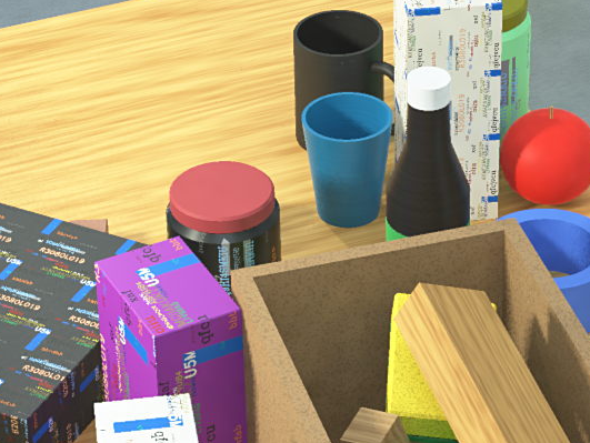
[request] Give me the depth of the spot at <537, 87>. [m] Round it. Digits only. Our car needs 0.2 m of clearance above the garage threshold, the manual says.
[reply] 3.6
